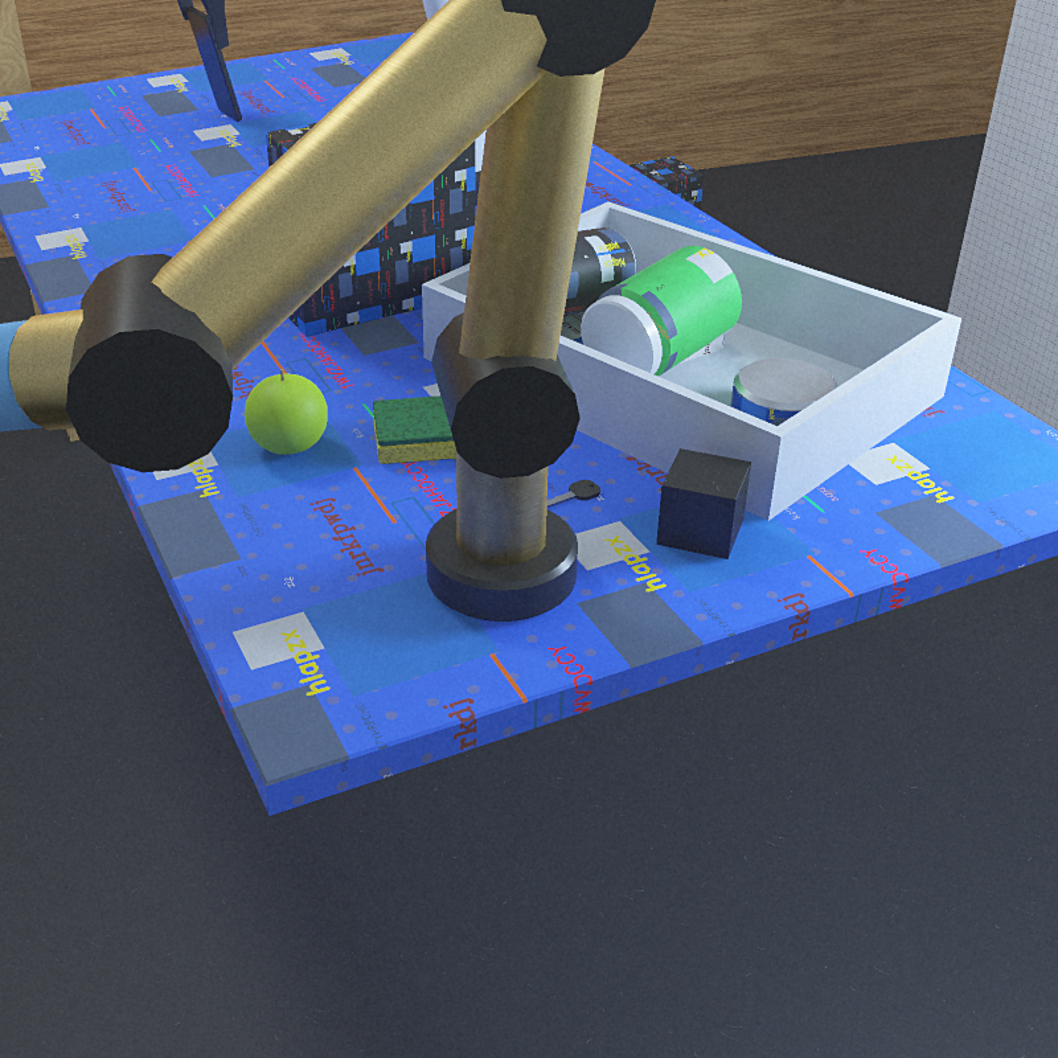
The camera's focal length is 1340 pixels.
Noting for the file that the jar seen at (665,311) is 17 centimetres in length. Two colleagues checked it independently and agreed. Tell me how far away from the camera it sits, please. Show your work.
Physical span = 17.0 cm (as stated)
Opposite edges: (603, 352), (731, 269)
Apparent span = √((731 - 603)² + (352 - 269)²) = 153 px
Depth = focal length × physical span / apparent span = 1340 × 17.0 / 153 = 148.9 cm
